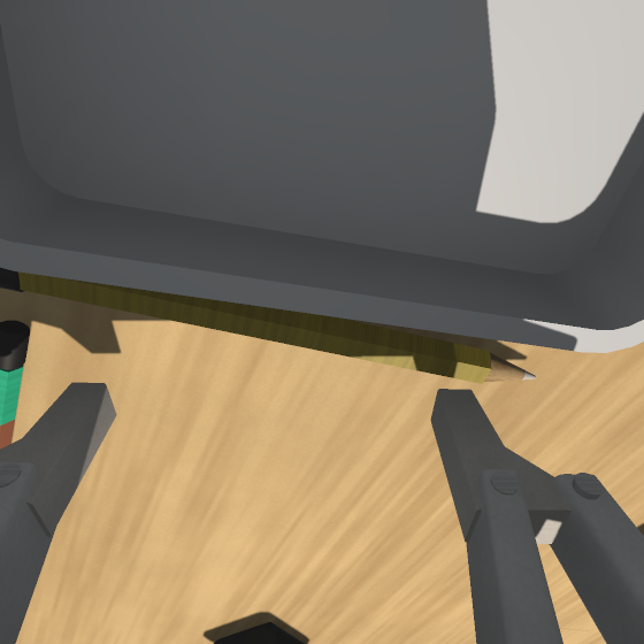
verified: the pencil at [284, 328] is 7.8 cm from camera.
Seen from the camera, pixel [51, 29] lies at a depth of 5.7 cm.
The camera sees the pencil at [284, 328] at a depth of 7.8 cm.
